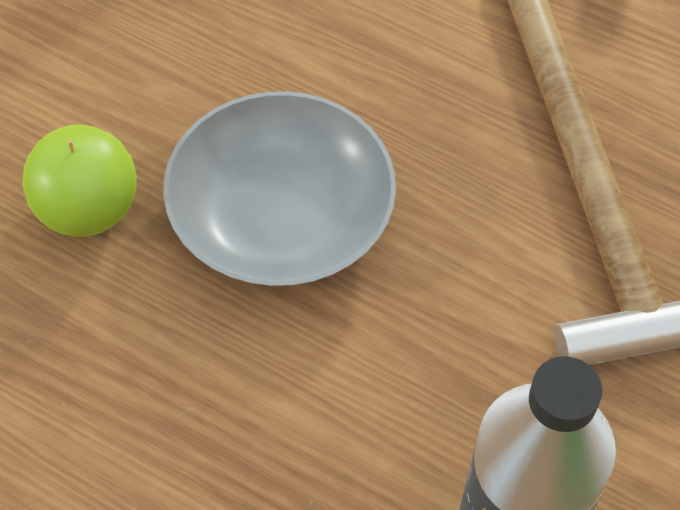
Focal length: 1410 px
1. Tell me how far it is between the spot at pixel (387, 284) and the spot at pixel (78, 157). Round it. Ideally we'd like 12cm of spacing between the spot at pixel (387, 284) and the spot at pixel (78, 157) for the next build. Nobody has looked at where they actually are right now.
20cm
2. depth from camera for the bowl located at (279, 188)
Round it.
89cm
